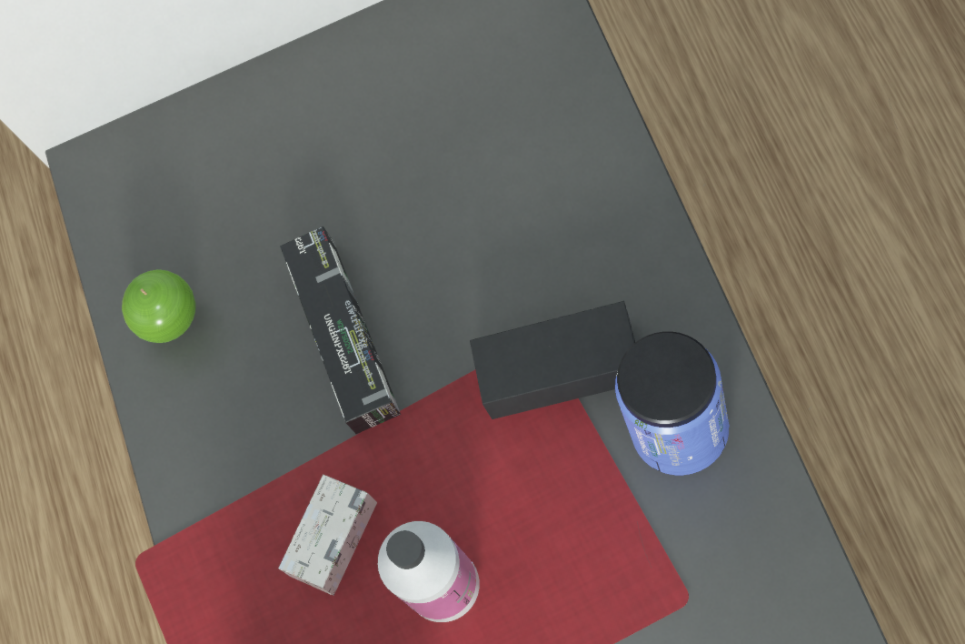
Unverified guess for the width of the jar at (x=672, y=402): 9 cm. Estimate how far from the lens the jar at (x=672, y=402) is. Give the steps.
Actual span ≈ 8.3 cm
Opposite edges: (625, 420), (721, 385)
Span in the image = √((721 − 625)² + (420 − 385)²) = 102 px
Focal length ≈ 1580 px
Distance from the camera = focal length × actual span / span in the image = 1580 × 8.3 / 102 = 128.6 cm
